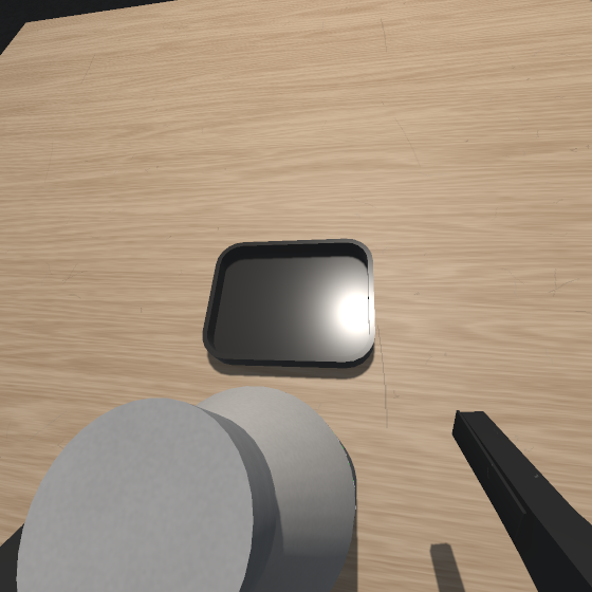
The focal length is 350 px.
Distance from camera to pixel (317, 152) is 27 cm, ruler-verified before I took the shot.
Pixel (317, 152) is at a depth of 27 cm.
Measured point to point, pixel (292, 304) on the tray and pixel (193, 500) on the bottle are 17.2 cm apart.
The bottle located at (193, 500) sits 4.2 cm from the camera.
